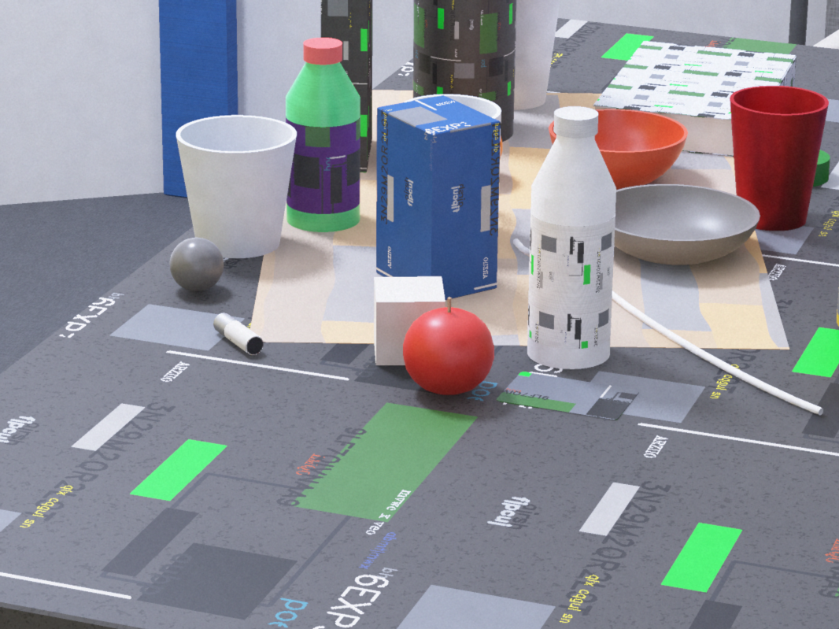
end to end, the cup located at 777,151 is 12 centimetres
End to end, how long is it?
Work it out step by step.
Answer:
True span ≈ 12.0 cm (your figure)
So the length is 12.0 cm.
